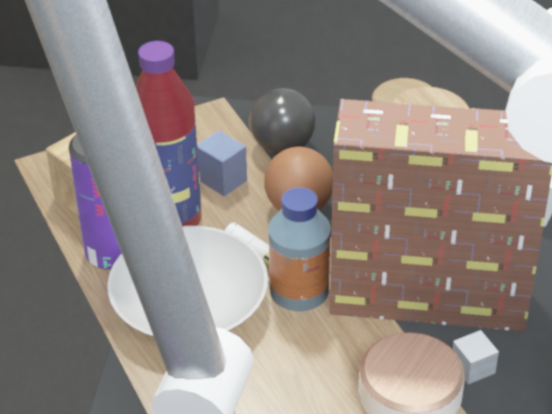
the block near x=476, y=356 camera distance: 41.1 inches
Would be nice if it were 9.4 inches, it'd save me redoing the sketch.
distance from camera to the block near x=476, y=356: 41.1 inches
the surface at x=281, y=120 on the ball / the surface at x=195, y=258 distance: 6.8 inches
